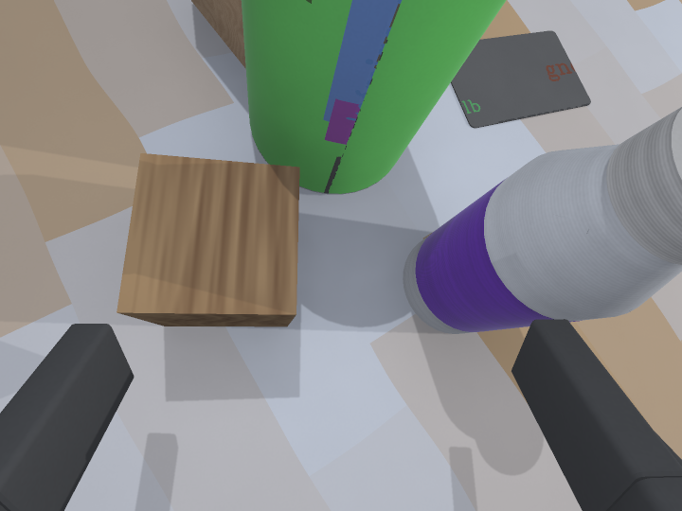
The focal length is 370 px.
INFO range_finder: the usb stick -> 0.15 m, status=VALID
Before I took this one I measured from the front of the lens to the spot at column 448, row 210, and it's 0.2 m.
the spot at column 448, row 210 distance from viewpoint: 0.2 m
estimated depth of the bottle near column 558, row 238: 0.094 m
